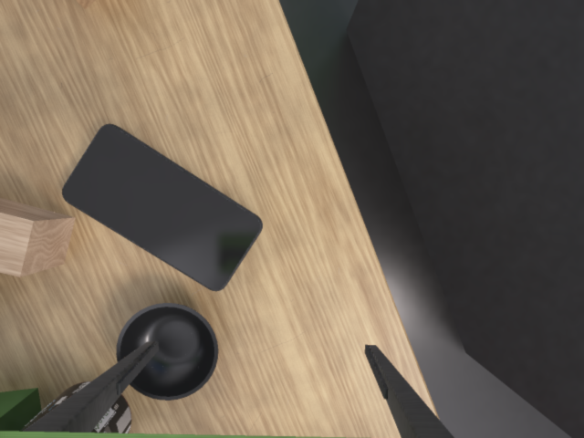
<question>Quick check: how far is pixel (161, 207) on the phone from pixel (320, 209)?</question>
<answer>approximately 13 cm</answer>
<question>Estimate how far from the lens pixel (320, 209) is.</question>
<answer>approximately 26.3 cm</answer>
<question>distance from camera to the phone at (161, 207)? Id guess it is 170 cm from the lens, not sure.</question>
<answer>approximately 24.8 cm</answer>
